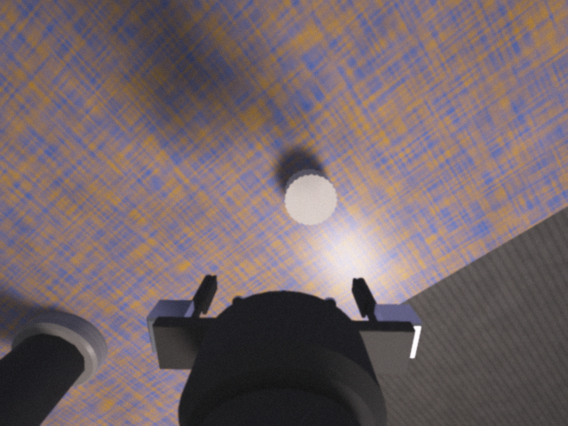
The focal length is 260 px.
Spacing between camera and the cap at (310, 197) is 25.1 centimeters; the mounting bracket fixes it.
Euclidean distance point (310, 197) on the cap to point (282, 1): 17.4 centimeters.
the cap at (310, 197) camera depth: 25.1 centimeters.
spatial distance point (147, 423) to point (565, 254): 161 centimeters.
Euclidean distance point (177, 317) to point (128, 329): 28.9 centimeters.
